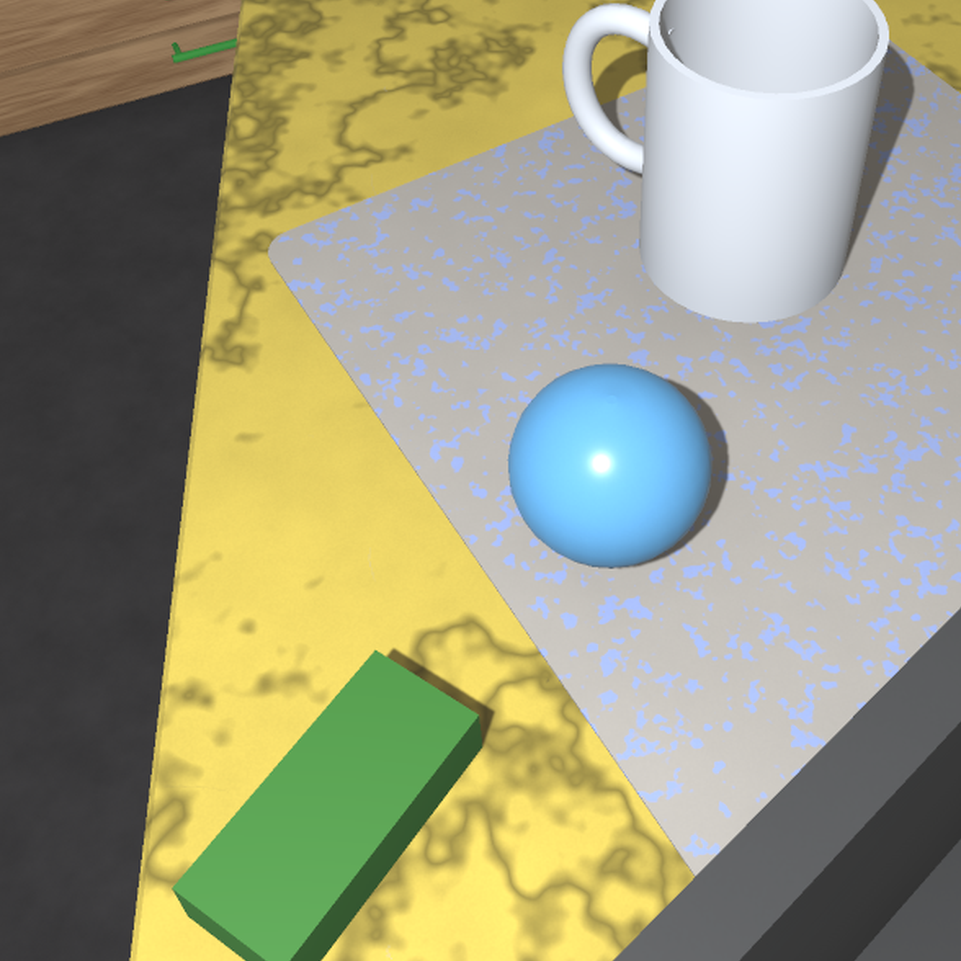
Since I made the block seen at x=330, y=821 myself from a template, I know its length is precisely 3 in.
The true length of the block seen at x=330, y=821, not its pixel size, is 3 in.
